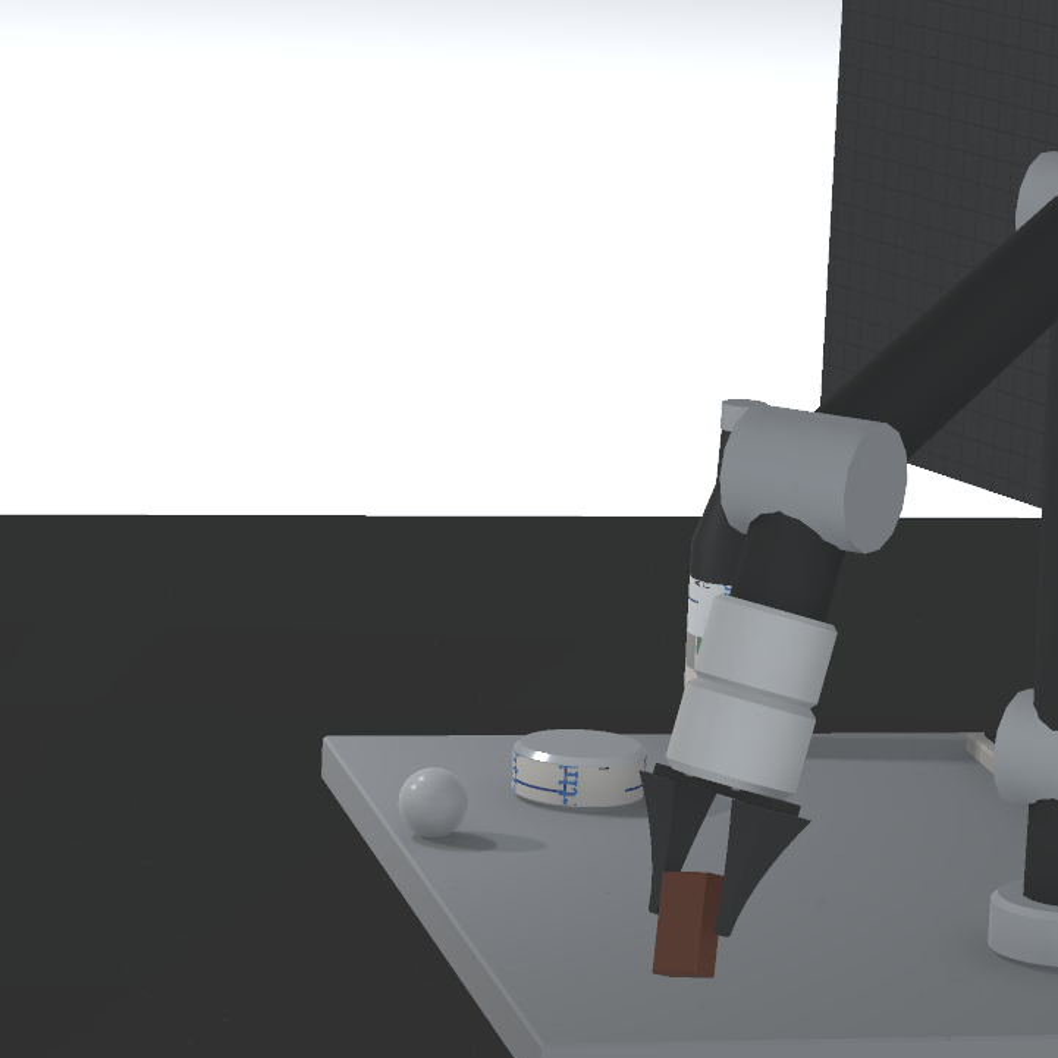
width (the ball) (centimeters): 4
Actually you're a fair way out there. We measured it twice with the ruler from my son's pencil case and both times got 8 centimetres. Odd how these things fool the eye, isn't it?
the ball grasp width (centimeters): 8
